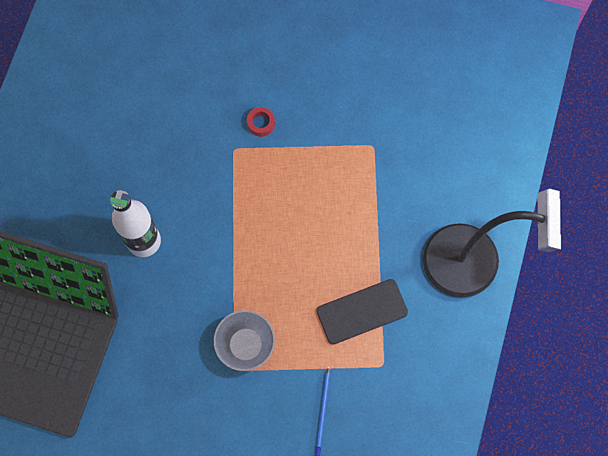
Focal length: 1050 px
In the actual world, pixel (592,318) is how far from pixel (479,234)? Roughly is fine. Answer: 1 m
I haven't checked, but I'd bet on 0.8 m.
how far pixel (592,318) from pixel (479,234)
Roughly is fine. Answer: 1 m
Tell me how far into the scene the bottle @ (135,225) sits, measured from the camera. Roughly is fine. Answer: 1.7 m
